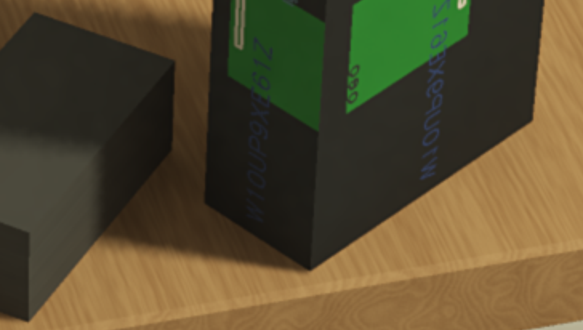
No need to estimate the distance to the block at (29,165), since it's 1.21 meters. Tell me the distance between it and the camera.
The depth is 1.21 meters.
